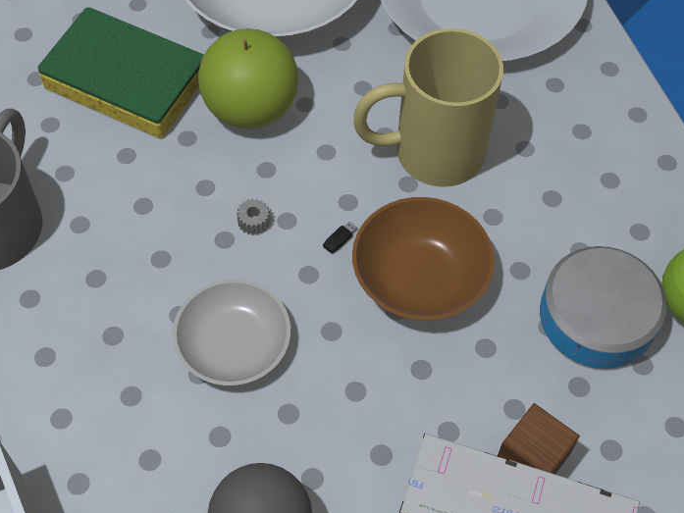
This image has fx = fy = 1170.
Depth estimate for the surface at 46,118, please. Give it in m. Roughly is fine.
0.94 meters
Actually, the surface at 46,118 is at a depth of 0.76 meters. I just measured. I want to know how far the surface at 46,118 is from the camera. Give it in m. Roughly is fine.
0.76 meters
